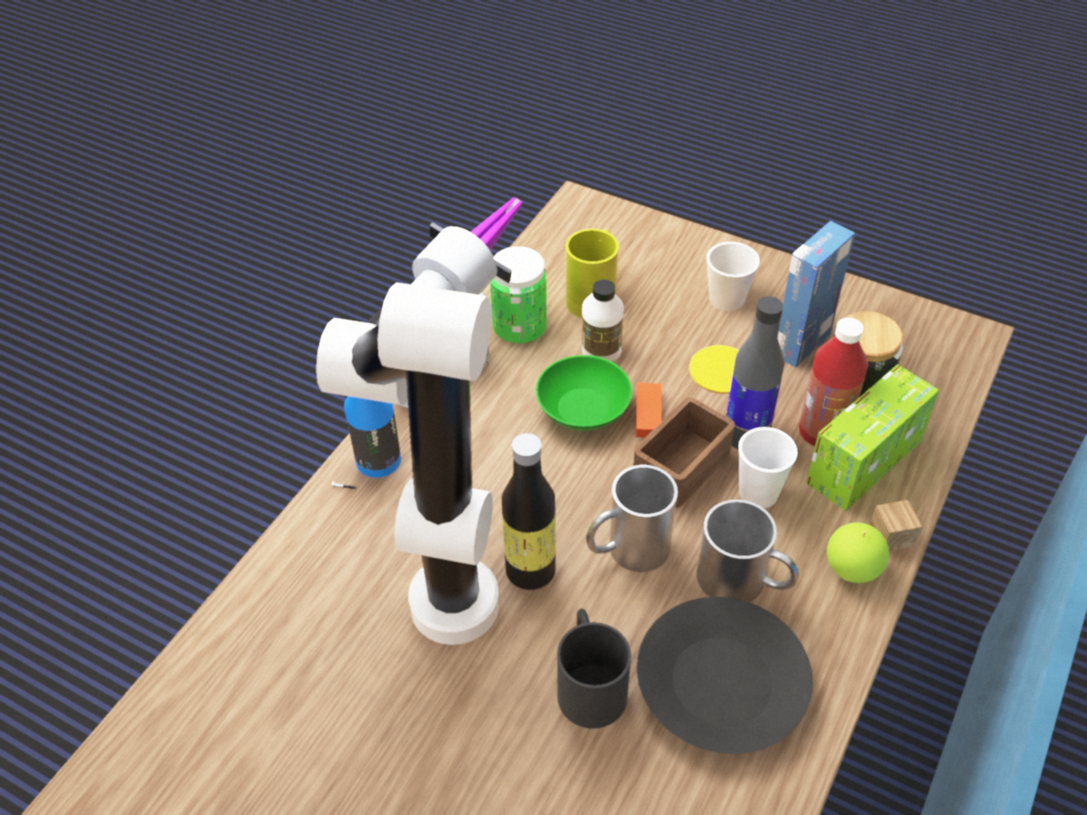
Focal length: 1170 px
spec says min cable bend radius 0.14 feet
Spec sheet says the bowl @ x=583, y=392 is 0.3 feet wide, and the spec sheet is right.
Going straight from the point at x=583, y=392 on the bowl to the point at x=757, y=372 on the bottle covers 0.6 feet.
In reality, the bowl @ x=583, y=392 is 0.3 feet wide.
